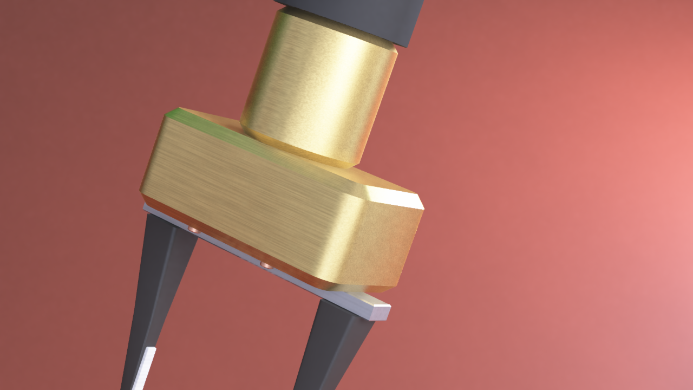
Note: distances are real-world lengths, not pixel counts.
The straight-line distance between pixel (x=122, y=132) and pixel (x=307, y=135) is 77.3 centimeters.
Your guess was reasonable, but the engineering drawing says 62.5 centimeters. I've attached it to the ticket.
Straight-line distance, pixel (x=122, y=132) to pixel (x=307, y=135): 62.5 centimeters.
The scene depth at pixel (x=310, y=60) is 32.7 centimeters.
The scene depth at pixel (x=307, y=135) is 32.9 centimeters.
